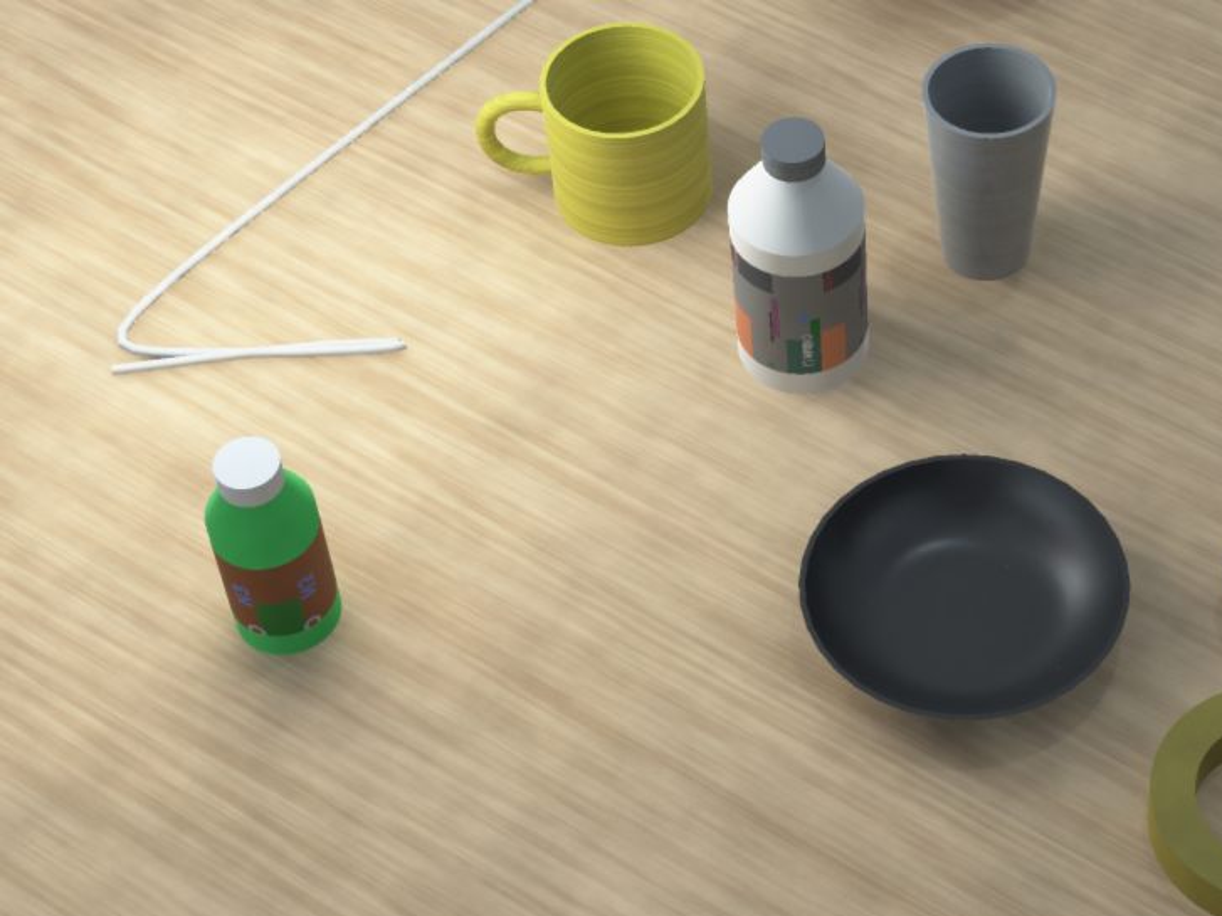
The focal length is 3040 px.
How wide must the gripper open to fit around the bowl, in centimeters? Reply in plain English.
The bowl measures 15 cm across.

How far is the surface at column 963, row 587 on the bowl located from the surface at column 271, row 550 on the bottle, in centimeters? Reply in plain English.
As the crow flies, the surface at column 963, row 587 on the bowl to the surface at column 271, row 550 on the bottle is 32 cm.

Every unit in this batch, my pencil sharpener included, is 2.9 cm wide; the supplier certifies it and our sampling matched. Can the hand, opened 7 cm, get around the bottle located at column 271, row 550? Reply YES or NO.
YES.

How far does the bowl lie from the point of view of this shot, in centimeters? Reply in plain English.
In camera coordinates, the bowl has a depth of 143 cm.

